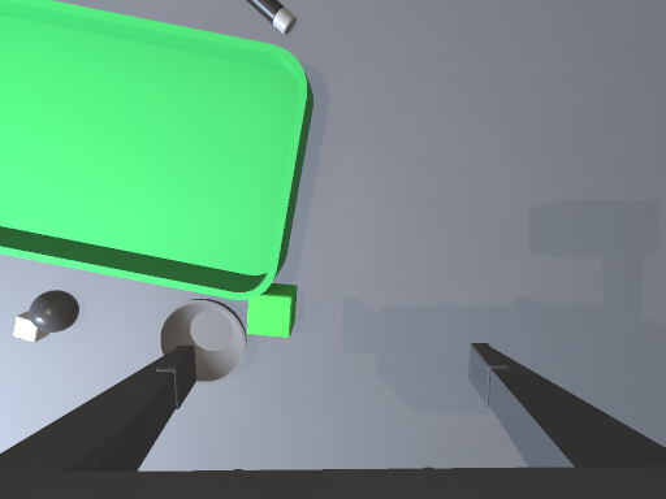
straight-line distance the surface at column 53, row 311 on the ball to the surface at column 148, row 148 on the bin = 6.7 inches
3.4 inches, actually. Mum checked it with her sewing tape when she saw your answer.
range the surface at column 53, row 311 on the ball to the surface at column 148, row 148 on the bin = 3.4 inches
